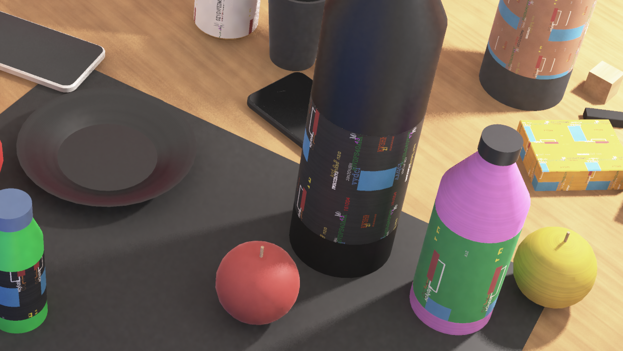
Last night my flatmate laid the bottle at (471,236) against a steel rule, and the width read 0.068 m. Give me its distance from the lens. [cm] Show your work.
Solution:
Physical size = 6.8 cm (from the question)
Edge pixels: (431, 214), (516, 243)
Size in the image = √((516 - 431)² + (243 - 214)²) = 90 px
Focal length ≈ 1120 px
Depth = focal length × physical size / size in the image = 1120 × 6.8 / 90 = 84.6 cm
